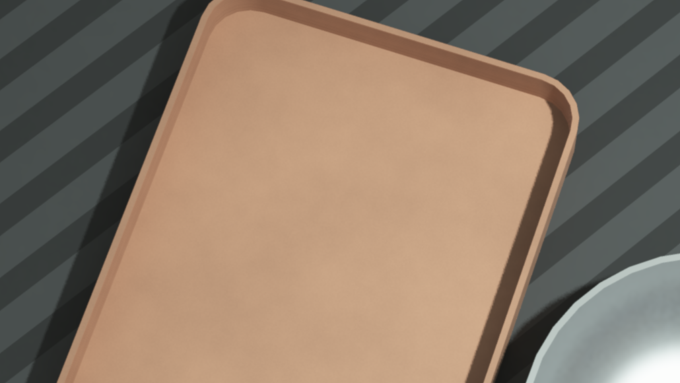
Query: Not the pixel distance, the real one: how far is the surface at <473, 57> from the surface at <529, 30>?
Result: 0.04 meters
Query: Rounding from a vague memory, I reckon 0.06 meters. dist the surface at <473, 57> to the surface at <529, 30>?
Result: 0.04 meters
